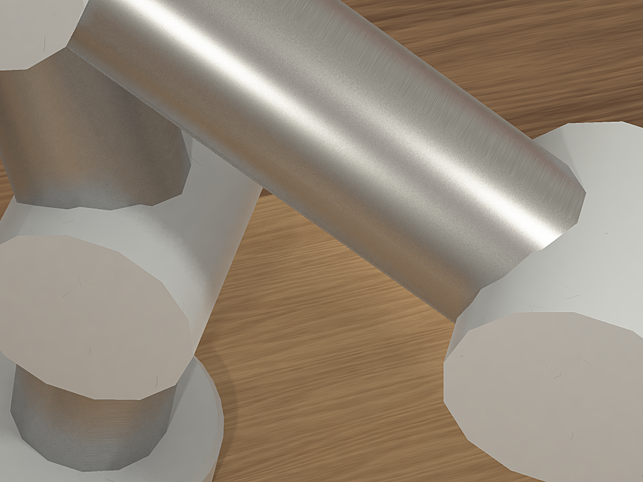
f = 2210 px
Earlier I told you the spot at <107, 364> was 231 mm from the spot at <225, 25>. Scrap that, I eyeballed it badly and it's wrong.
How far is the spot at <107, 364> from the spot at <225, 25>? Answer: roughly 207 mm
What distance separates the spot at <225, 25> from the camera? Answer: roughly 883 mm
